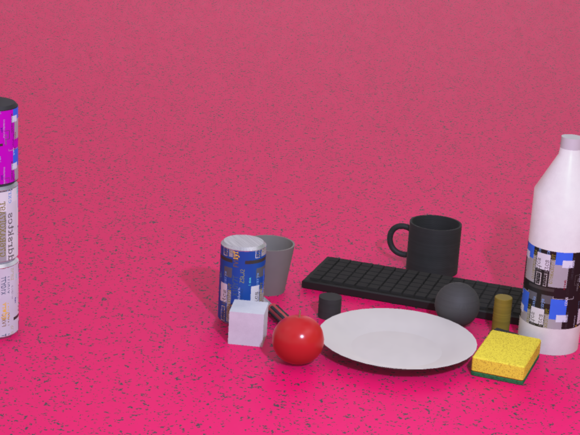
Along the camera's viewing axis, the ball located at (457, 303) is 204 centimetres out.
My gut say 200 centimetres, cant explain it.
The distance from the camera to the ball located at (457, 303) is 204 centimetres.
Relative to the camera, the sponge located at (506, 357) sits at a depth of 191 centimetres.
